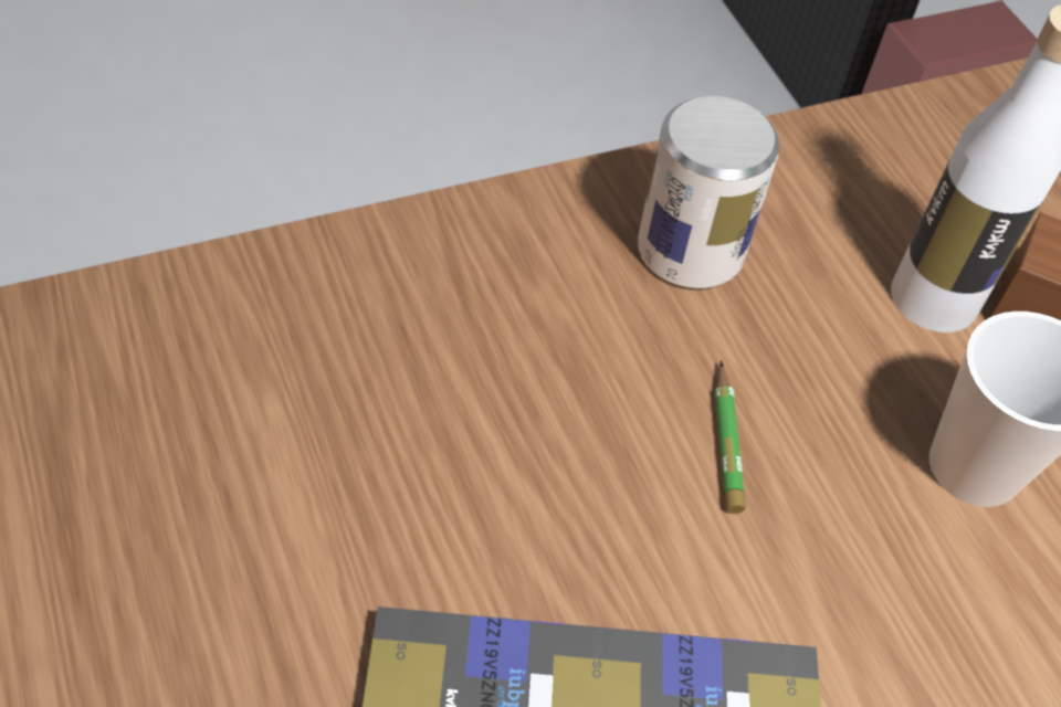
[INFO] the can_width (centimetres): 7.2
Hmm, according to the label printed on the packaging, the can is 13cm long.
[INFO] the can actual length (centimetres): 13
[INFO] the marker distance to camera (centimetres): 78.9
